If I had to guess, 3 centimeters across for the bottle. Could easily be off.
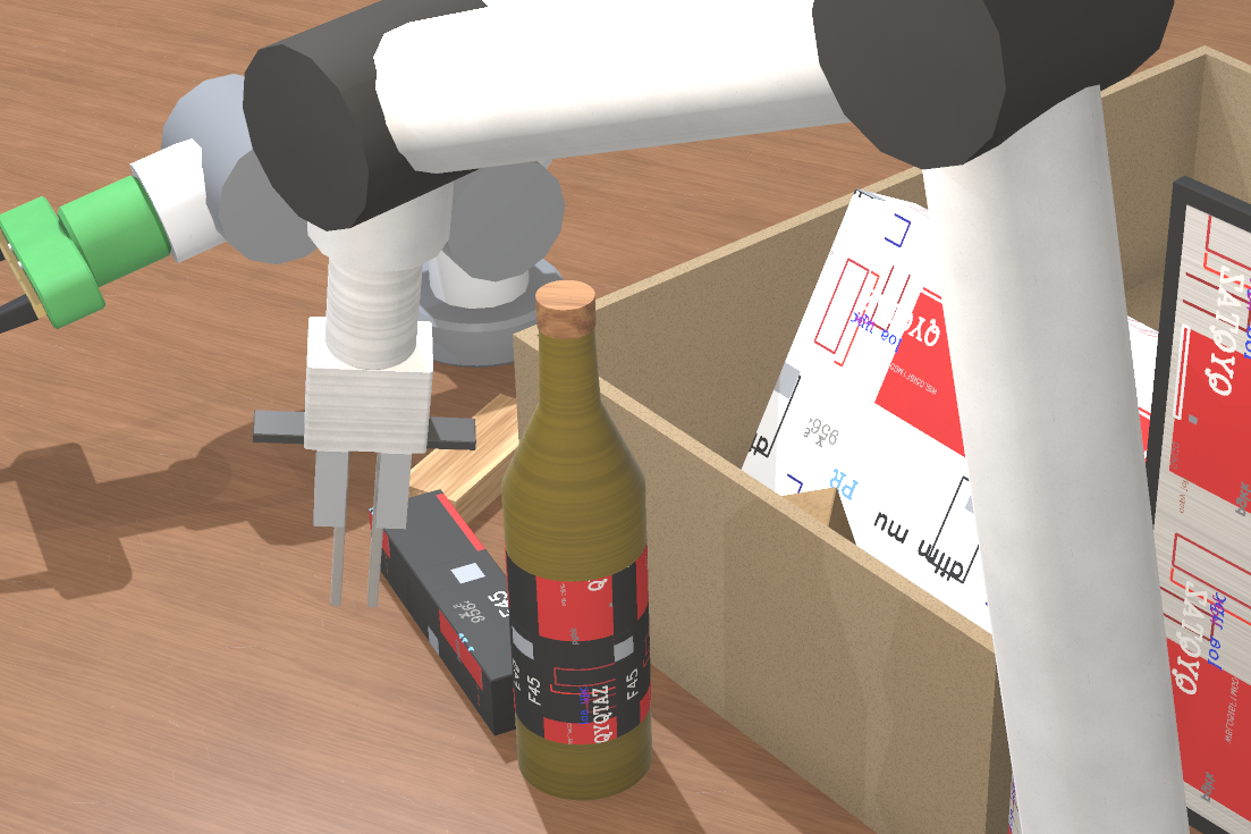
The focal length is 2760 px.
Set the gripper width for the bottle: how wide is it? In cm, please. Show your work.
Distance from the camera ≈ 145.3 cm
Endpoints: (505, 544), (646, 536)
Span in the image = √((646 - 505)² + (544 - 536)²) = 141 px
Actual span = distance from the camera · span in the image / focal length = 145.3 · 141 / 2760 = 7.4 cm
